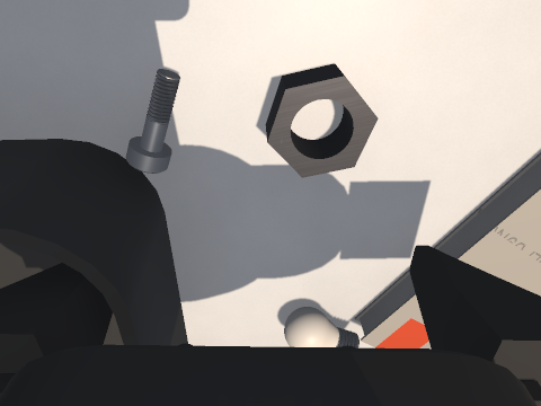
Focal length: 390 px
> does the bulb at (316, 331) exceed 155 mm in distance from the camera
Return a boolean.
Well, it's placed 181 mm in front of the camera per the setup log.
true
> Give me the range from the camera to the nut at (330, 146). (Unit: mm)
142 mm
